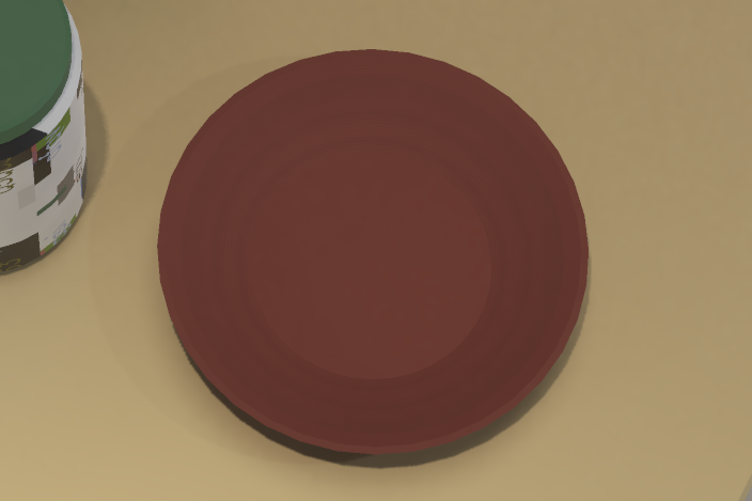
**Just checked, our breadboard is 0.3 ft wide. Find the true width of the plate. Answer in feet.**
0.5 ft

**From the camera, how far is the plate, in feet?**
5.1 ft

